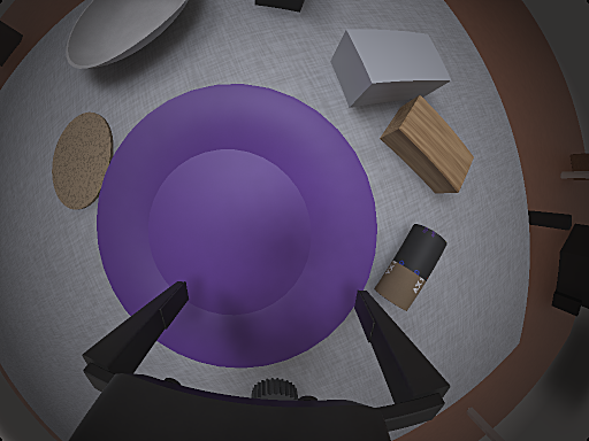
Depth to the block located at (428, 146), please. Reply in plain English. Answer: The z-distance from the camera to the block located at (428, 146) is 136 millimetres.
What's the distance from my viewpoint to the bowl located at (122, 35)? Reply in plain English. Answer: Seen from the camera, the bowl located at (122, 35) lies at a depth of 123 millimetres.
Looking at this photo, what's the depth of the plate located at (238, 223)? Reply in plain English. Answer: The z-distance from the camera to the plate located at (238, 223) is 155 millimetres.
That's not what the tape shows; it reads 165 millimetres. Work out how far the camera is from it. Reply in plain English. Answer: Measured from the camera, the plate located at (238, 223) is 165 millimetres away.
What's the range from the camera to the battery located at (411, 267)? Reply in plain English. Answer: Relative to the camera, the battery located at (411, 267) sits at a depth of 156 millimetres.
